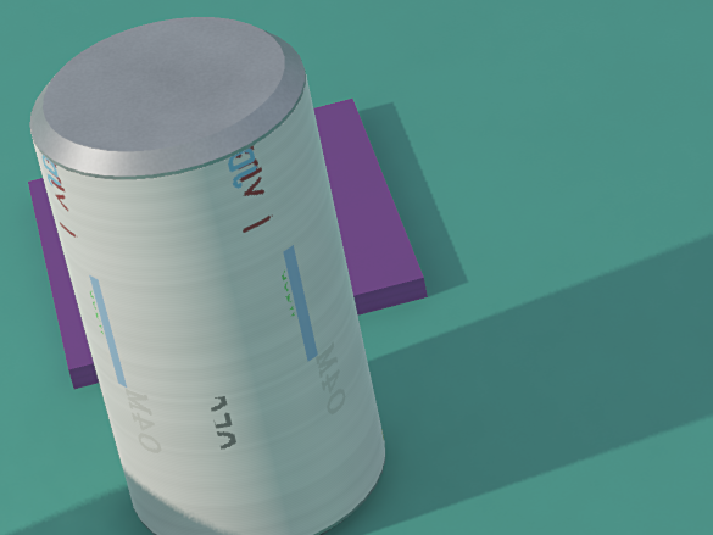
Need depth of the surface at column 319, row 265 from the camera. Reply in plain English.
Close to 757 millimetres.
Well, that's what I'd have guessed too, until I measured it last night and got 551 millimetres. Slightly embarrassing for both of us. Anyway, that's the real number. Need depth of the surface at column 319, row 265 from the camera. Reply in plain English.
551 millimetres from the camera.
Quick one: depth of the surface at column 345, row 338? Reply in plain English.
The camera is 563 millimetres from the surface at column 345, row 338.
